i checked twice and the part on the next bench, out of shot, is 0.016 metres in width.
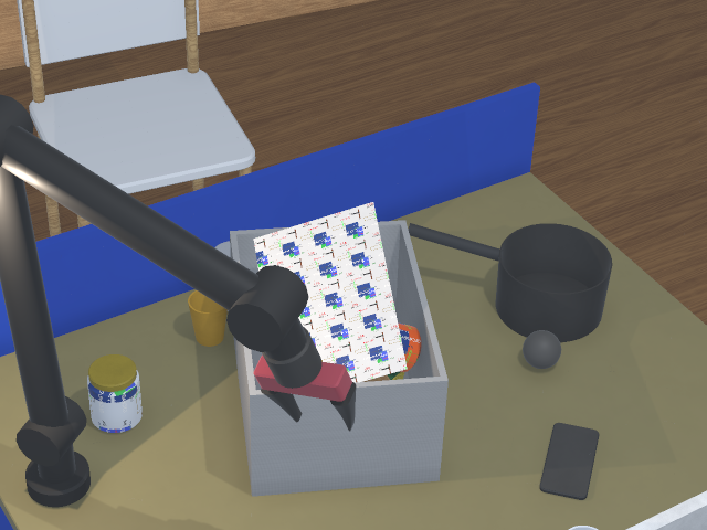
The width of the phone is 0.07 metres.
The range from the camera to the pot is 2.89 metres.
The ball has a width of 0.06 metres.
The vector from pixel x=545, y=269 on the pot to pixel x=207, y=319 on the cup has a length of 0.65 metres.
